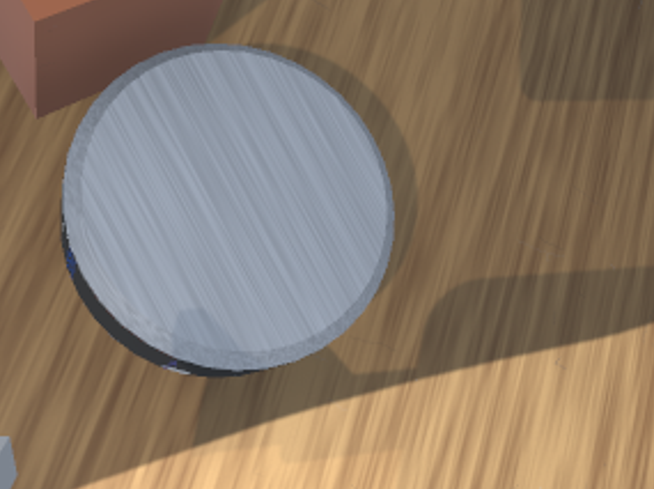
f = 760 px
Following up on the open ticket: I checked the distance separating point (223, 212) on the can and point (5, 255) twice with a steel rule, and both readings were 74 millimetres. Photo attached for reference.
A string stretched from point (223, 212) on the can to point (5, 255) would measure 74 millimetres.
